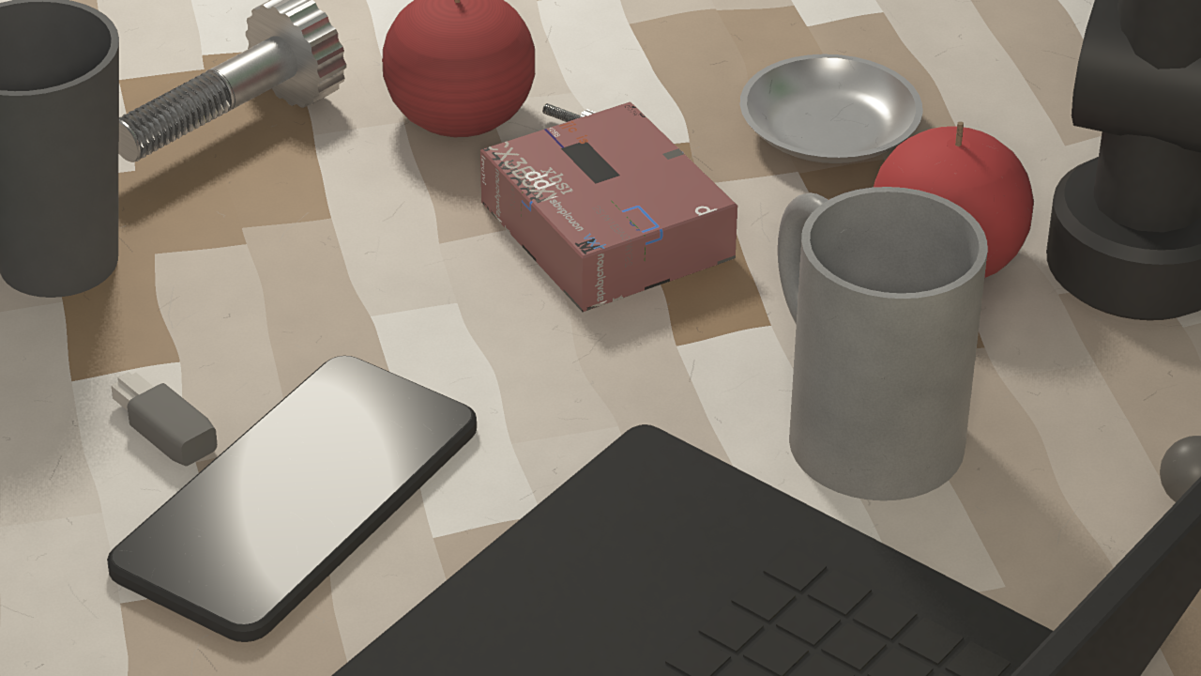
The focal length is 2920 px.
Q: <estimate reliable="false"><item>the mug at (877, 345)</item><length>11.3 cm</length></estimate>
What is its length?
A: 11.5 cm.
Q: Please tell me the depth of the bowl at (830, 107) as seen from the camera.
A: 126.6 cm.
